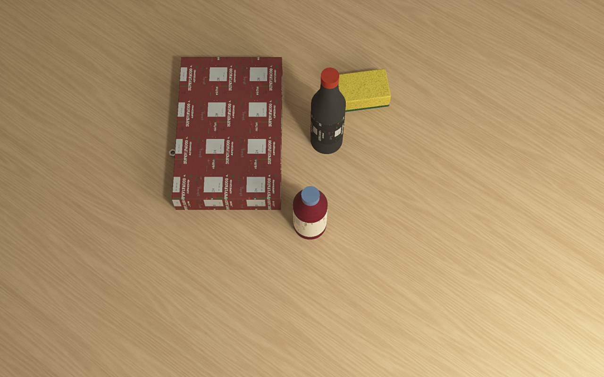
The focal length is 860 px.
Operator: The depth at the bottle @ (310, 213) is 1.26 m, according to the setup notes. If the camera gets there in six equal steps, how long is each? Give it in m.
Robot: 0.21 m.
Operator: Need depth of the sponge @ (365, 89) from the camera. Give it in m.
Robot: Approximately 1.41 m.
